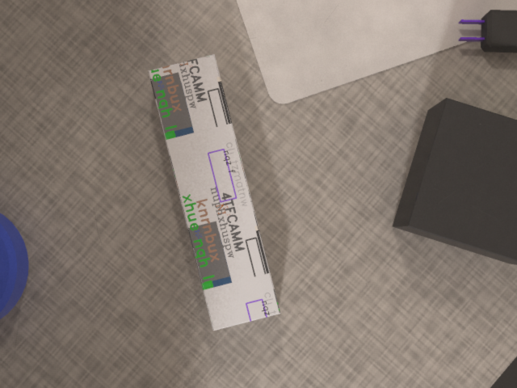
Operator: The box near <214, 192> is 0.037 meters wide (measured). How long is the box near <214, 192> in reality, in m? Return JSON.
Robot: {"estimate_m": 0.144}
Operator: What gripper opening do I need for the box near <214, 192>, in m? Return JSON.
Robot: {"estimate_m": 0.037}
